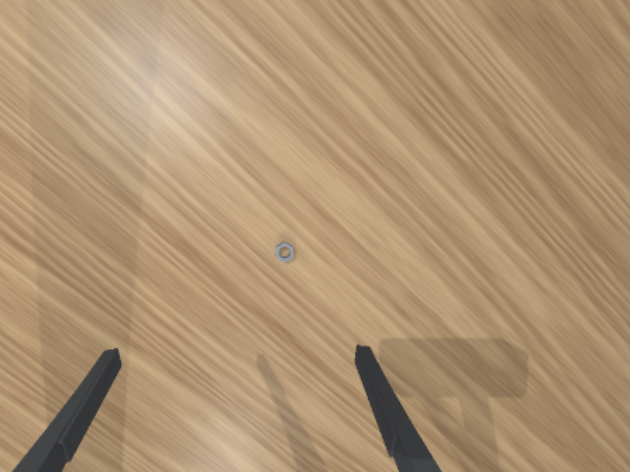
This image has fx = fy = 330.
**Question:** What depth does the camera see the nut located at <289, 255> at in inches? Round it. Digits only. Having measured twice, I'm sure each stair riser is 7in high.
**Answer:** 9

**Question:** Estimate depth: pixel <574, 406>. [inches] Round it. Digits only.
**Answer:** 12

